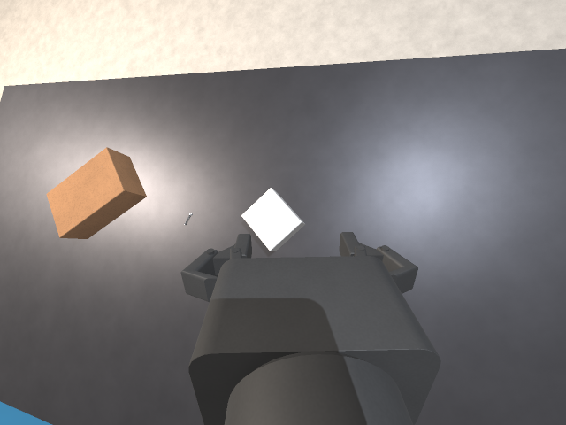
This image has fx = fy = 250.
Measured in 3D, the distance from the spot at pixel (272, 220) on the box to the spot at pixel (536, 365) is 38.5 cm.
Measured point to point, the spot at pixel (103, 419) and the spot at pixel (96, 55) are 186.2 cm apart.
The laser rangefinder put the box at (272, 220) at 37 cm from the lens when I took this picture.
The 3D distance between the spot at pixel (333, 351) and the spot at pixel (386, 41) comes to 124.7 cm.
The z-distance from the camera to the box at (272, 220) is 37 cm.
